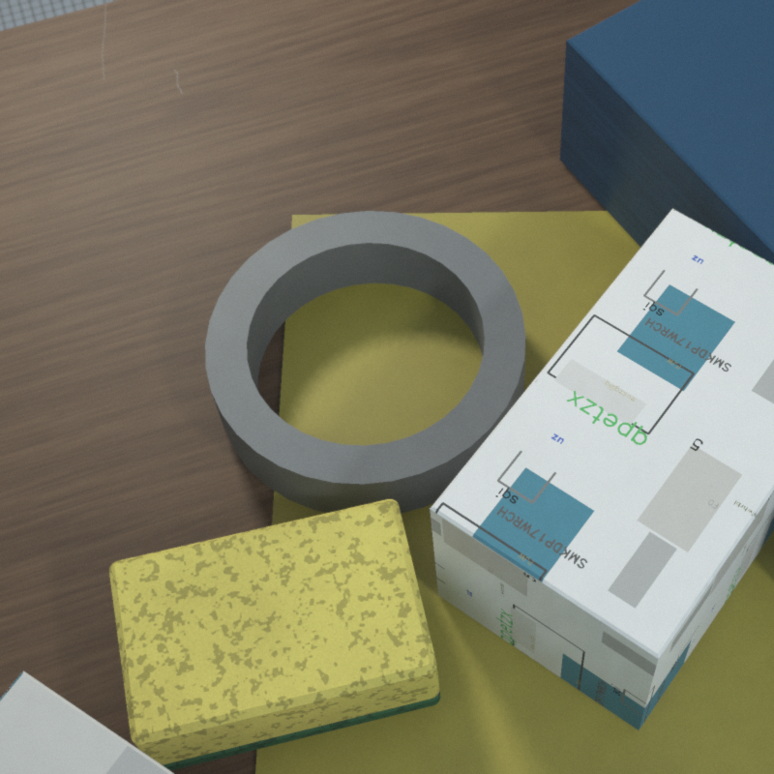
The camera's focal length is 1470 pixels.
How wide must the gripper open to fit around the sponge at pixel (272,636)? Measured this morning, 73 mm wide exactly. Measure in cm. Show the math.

Real size ≈ 7.3 cm (your figure)
There's nothing to calculate: the width is 7.3 cm.
